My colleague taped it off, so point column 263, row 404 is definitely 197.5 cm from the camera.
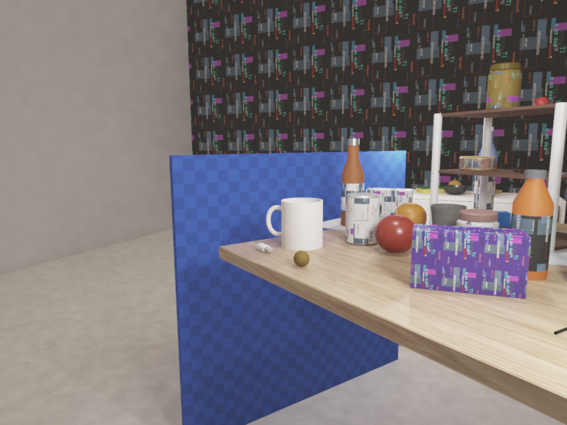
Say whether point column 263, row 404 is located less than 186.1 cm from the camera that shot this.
No.

